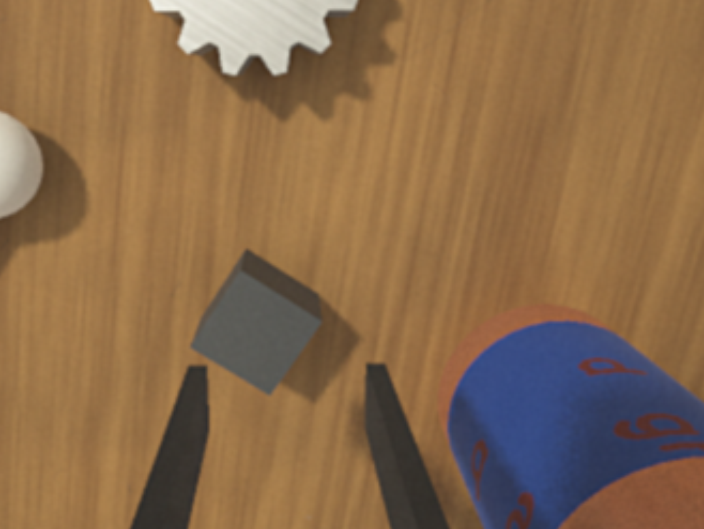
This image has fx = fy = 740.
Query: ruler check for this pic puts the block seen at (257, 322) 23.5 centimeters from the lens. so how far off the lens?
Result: 23.5 centimeters
